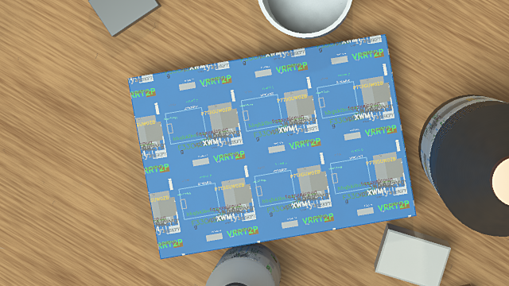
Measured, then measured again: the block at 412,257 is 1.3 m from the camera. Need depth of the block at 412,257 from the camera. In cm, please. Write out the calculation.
Distance from the camera ≈ 130.0 cm, as given
No estimate is needed, so the answer is 130.0 cm.
